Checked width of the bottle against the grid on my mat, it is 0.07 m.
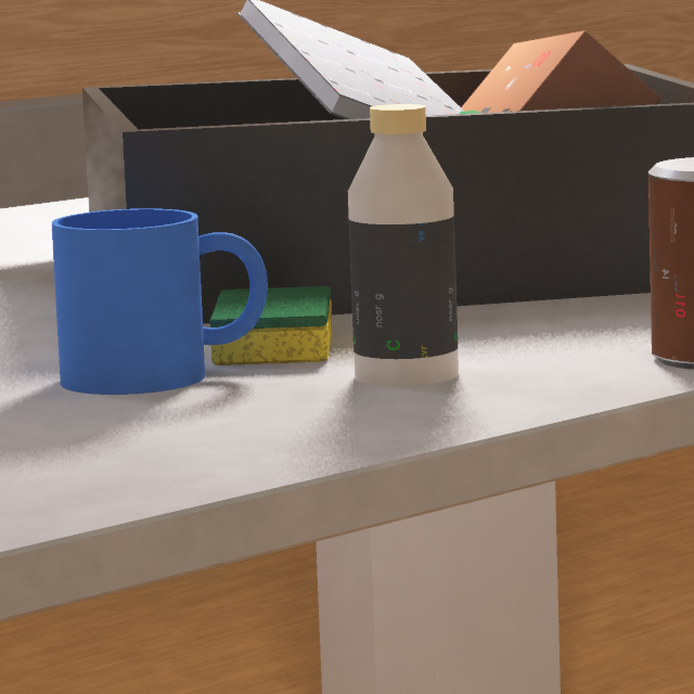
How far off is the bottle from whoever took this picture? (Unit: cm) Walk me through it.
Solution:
Physical span ≈ 7.0 cm (your figure)
Edges: (349, 247), (454, 243)
Span in the image = √((454 − 349)² + (247 − 243)²) = 105 px
Focal length ≈ 2640 px
Depth = focal length × physical span ÷ span in the image = 2640 × 7.0 ÷ 105 = 176.0 cm
